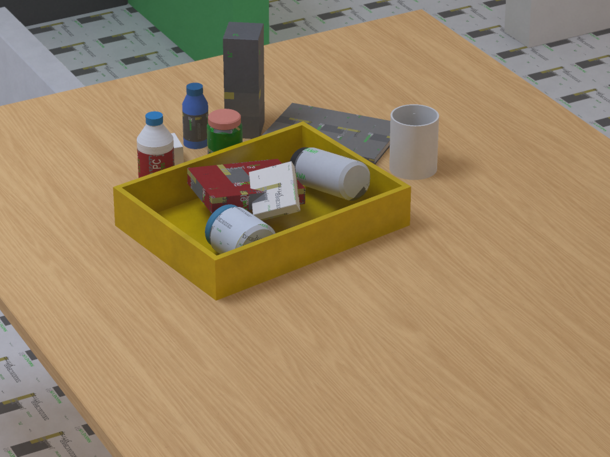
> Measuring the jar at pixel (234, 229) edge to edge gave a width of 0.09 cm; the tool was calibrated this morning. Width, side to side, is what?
0.09 cm can't be right. It looks like about 0.09 m.
